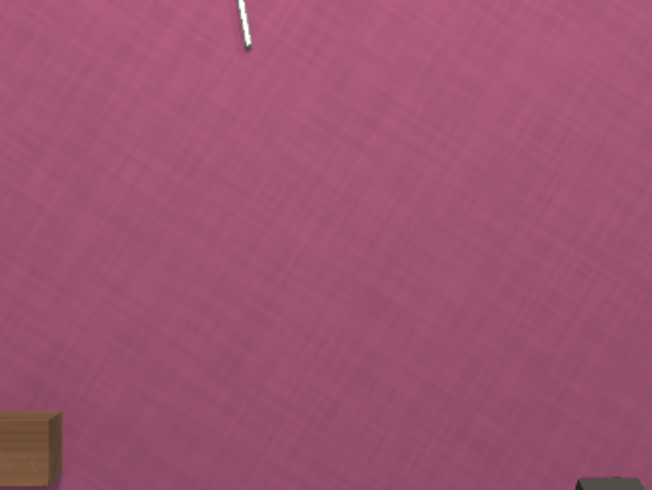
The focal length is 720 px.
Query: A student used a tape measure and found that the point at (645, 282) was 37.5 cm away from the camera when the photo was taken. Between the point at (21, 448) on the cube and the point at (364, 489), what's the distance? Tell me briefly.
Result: The point at (21, 448) on the cube and the point at (364, 489) are 16 cm apart.
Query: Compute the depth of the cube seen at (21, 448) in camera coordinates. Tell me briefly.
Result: Measured from the camera, the cube seen at (21, 448) is 29.7 cm away.
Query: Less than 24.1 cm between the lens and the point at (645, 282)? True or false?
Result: False.
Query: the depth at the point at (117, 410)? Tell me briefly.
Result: The point at (117, 410) has a depth from the camera of 33.2 cm.
